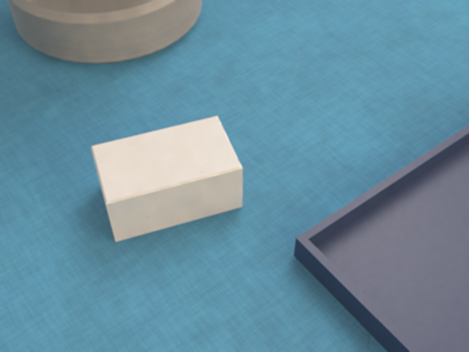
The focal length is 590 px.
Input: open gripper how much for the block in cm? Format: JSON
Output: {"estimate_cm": 6.1}
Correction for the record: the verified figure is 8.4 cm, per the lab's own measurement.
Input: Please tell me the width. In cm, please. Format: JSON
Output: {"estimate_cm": 8.4}
